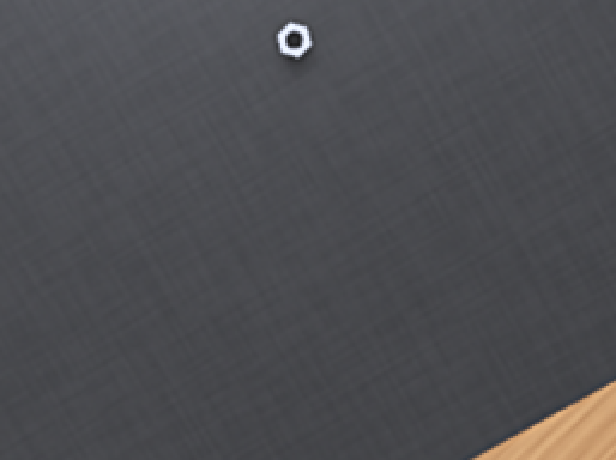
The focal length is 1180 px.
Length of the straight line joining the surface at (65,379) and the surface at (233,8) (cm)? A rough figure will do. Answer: 14 cm
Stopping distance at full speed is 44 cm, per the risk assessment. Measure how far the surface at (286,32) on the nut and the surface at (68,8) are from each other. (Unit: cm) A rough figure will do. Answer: 7 cm
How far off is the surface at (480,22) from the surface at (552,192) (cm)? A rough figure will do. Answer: 6 cm
